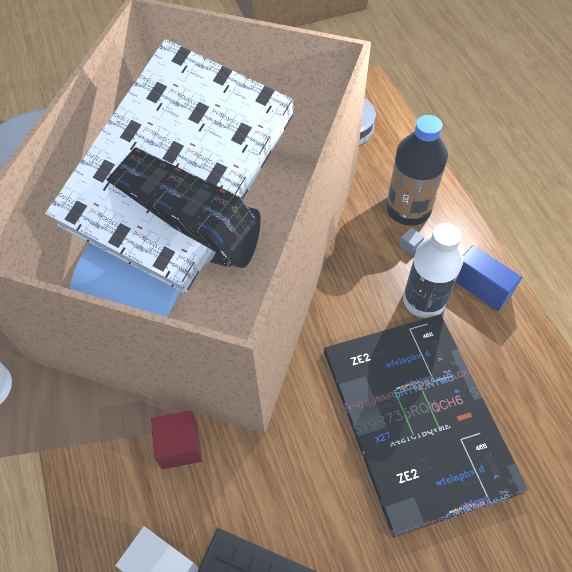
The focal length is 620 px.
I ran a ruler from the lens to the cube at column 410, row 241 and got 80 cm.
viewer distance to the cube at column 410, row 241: 80 cm
